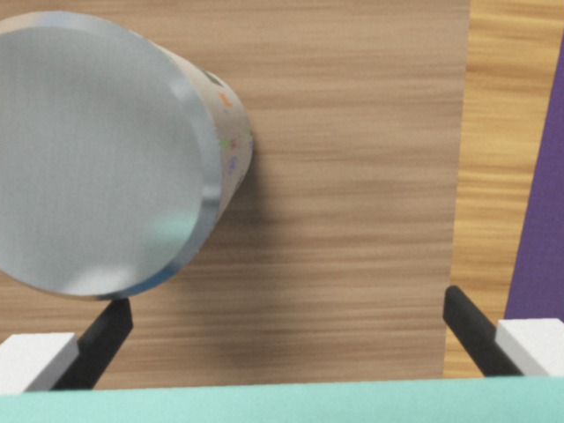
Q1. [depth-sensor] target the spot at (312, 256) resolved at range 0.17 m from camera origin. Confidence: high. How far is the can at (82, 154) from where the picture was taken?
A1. About 0.075 m

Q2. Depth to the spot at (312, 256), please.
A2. 0.17 m

